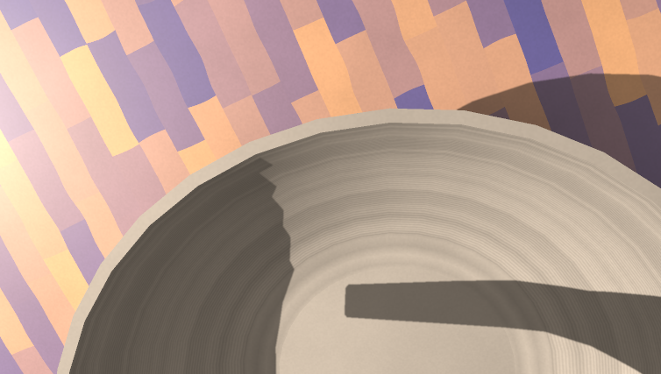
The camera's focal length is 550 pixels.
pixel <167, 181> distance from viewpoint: 16.9 cm
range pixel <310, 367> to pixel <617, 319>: 9.2 cm
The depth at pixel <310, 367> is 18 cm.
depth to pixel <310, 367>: 18 cm
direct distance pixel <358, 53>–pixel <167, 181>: 7.1 cm
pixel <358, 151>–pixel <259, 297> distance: 6.5 cm
